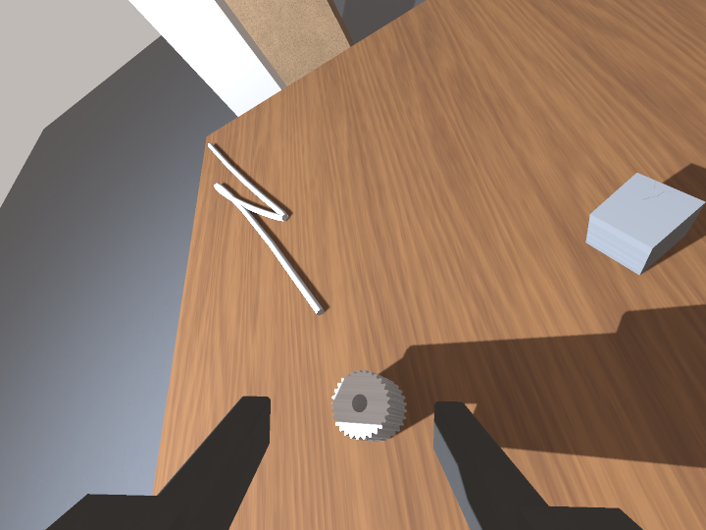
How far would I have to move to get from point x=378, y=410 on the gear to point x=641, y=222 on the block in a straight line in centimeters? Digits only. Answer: 13.6
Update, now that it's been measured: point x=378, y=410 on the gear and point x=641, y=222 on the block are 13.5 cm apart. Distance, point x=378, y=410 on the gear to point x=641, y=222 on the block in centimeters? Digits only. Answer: 13.5
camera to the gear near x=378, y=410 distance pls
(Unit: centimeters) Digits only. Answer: 15.8
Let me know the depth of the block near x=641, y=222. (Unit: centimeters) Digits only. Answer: 13.9
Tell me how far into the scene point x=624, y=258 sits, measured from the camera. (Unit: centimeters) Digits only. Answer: 15.3
